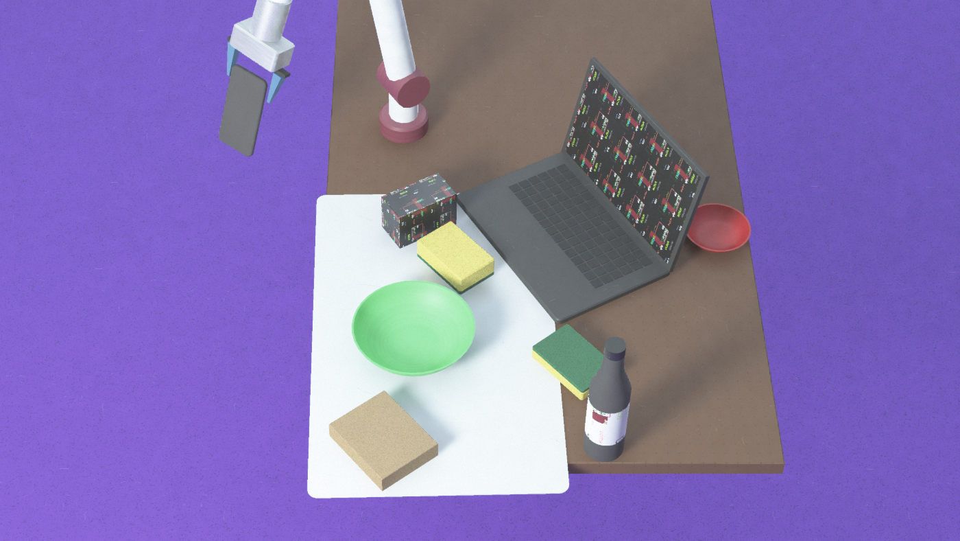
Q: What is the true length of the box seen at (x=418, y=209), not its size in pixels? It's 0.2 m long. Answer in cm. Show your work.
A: Physical span ≈ 20.0 cm, as given
Answer: 20.0 cm
